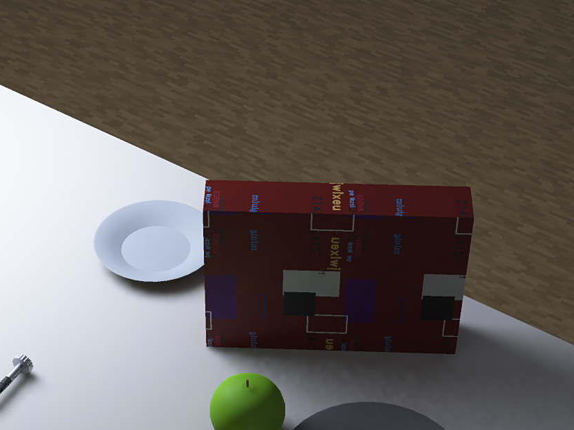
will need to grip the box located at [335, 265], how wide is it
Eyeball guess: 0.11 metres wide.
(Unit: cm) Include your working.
Distance ≈ 159.1 cm
Edges: (204, 263), (466, 270)
Size in pixels = √((466 - 204)² + (270 - 263)²) = 262 px
Focal length ≈ 1440 px
Physical size = distance × size in pixels / focal length = 159.1 × 262 / 1440 = 28.9 cm
